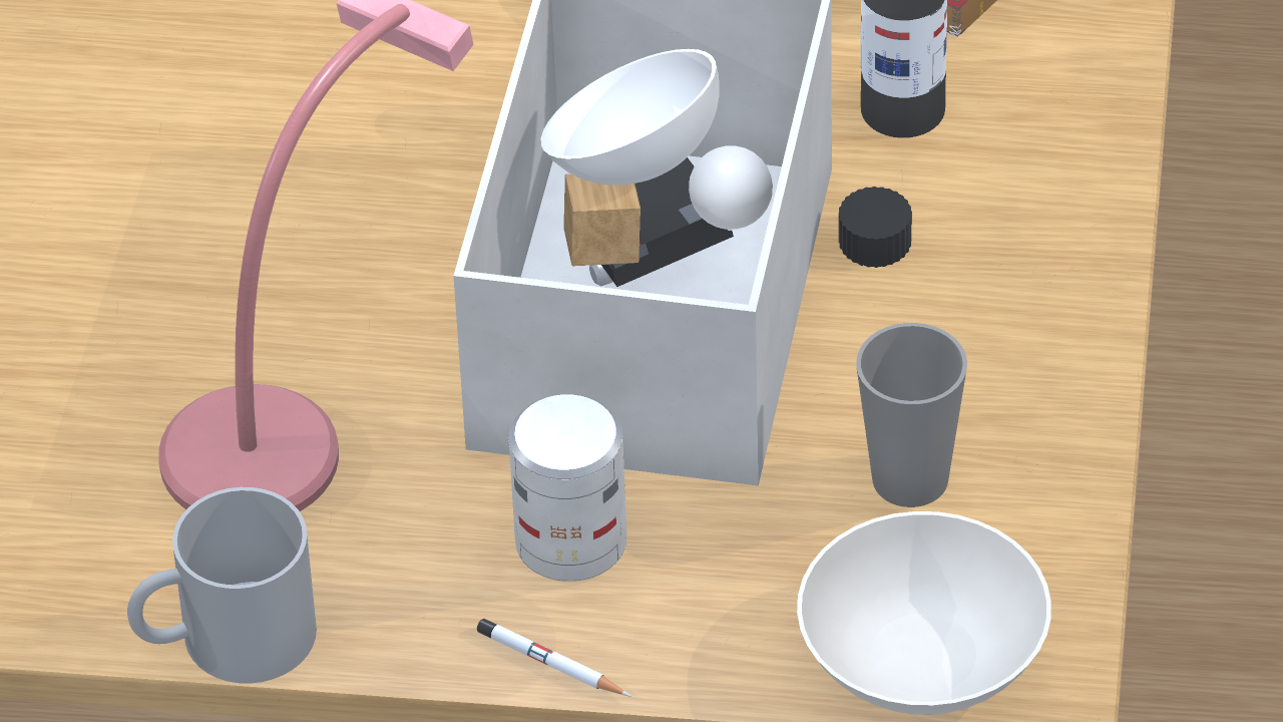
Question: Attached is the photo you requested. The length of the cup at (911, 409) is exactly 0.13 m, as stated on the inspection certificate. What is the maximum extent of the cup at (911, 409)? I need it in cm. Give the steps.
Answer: True span ≈ 13.0 cm (as stated)
There's nothing to calculate: the length is 13.0 cm.
